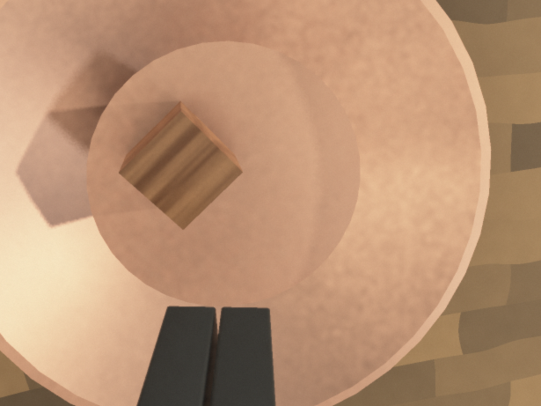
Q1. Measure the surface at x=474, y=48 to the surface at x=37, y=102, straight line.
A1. 0.127m

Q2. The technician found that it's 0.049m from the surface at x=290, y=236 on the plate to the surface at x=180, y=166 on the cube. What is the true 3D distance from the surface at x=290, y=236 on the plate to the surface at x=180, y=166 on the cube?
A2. 0.049m

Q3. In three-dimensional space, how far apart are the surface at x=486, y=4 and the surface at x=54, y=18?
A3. 0.123m

